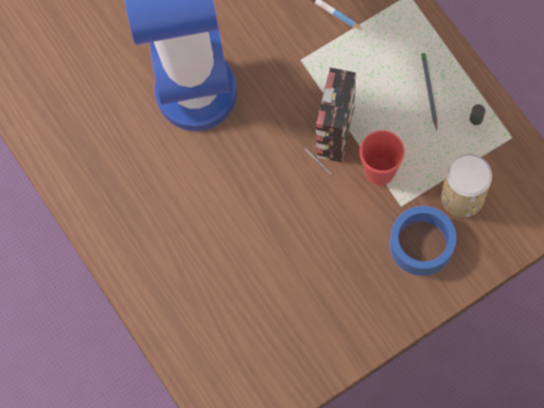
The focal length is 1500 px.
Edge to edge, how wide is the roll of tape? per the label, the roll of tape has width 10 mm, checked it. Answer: Roughly 10 cm. The 10 mm figure must have the wrong number or unit.
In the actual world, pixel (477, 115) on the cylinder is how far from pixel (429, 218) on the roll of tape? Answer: 18 cm
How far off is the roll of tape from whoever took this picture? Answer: 230 cm
